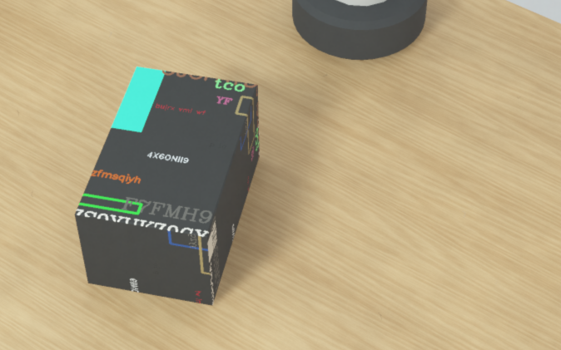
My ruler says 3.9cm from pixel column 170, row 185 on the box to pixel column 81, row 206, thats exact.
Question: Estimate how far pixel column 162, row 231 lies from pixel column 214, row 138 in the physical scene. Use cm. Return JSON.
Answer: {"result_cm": 5.6}

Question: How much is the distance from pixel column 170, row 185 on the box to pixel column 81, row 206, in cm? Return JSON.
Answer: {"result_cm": 3.9}

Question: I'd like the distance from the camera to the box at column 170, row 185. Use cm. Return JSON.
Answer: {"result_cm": 56.6}

